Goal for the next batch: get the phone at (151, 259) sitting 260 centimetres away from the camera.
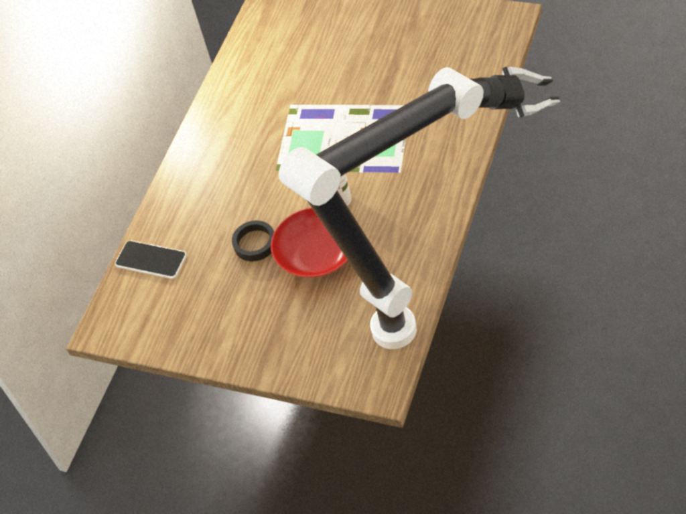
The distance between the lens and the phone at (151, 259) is 294 centimetres.
